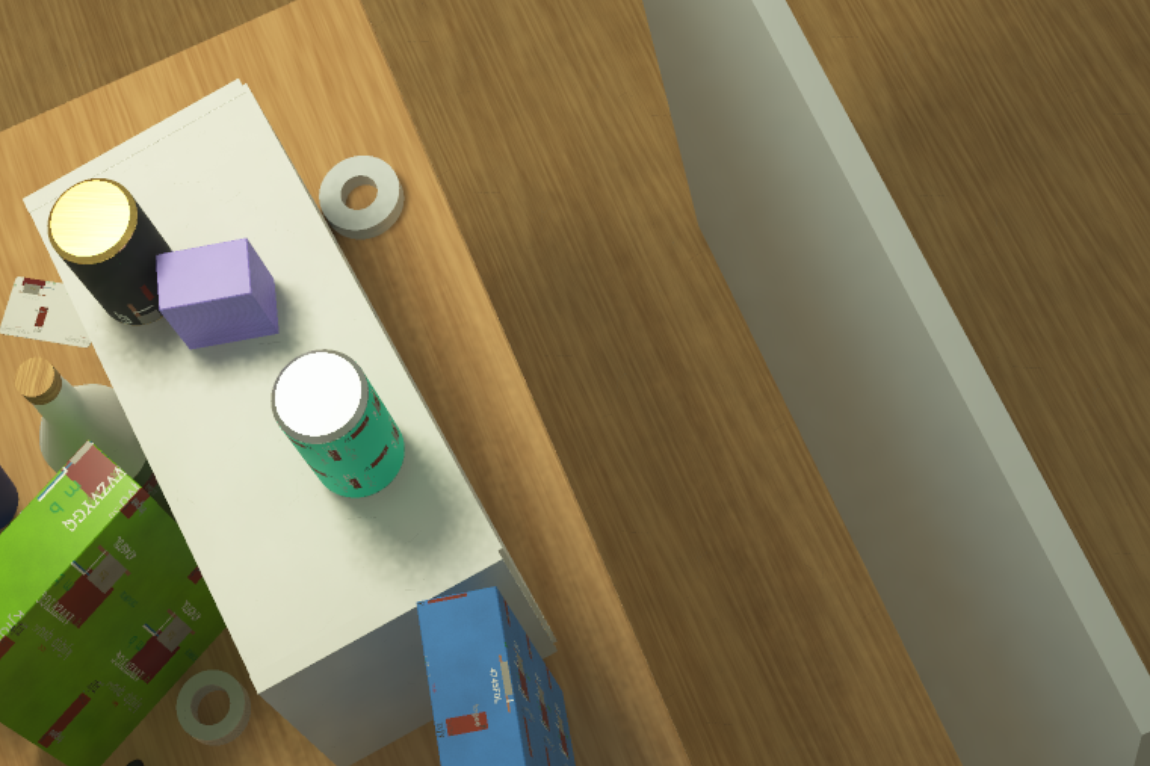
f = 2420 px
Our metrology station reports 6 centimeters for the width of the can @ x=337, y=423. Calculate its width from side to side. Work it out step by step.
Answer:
True size ≈ 6.0 cm (given)
There's nothing to calculate: the width is 6.0 cm.
